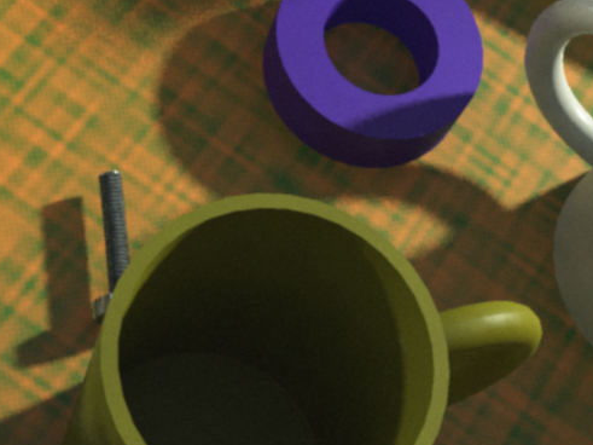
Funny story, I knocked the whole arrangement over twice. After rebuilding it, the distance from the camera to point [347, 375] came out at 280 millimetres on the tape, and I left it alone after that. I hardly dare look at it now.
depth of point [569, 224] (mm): 331
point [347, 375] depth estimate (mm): 280
